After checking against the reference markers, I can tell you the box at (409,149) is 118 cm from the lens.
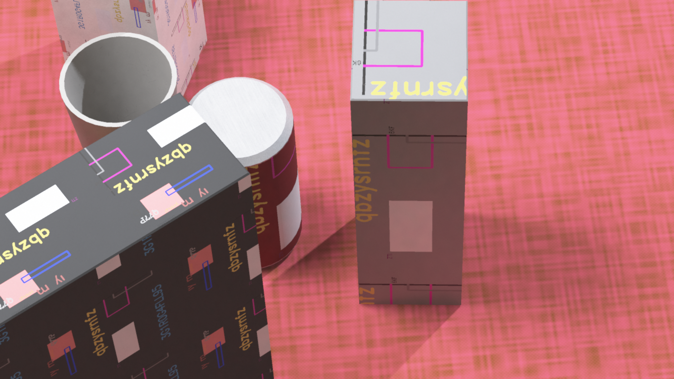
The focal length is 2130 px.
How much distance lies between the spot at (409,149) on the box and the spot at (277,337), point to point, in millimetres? Roughly 190mm.
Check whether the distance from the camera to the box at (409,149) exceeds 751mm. Yes.
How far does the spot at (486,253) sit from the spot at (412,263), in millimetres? Roughly 78mm.
